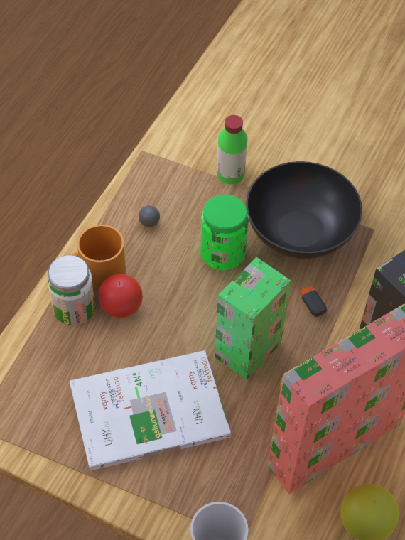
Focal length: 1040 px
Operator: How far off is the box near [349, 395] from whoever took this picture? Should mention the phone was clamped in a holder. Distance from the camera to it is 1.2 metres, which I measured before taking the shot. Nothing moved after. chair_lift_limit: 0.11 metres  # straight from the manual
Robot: 1.2 metres
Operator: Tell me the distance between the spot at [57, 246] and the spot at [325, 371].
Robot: ~1.38 metres
